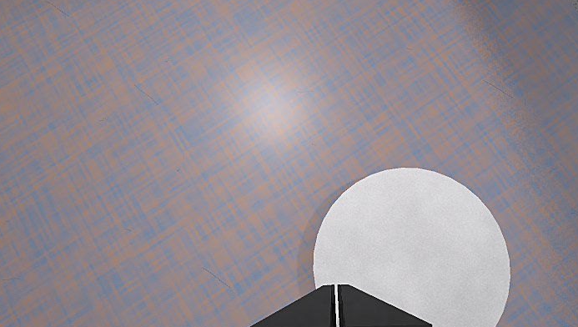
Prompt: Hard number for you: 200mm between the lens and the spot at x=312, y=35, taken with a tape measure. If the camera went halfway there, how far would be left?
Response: 100mm

